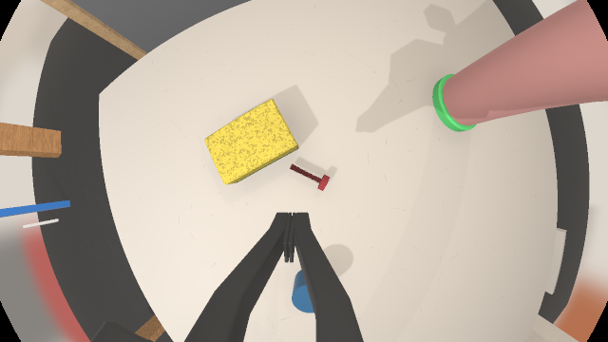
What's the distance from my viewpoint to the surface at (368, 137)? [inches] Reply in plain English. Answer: I'd estimate 10.2 inches.
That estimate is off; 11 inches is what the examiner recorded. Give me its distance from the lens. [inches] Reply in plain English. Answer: The camera is 11 inches from the surface at (368, 137).
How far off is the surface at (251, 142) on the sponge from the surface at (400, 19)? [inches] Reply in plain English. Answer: Straight line: 13.5 inches.
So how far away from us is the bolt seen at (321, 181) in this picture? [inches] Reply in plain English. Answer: The camera is 10.3 inches from the bolt seen at (321, 181).
